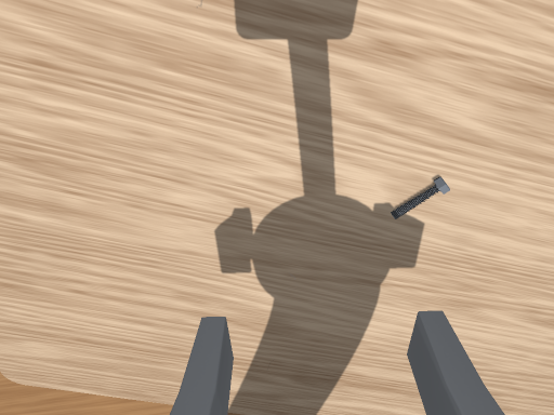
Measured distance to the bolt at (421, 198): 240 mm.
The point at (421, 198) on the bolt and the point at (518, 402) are 300 mm apart.
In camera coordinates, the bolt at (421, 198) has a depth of 240 mm.
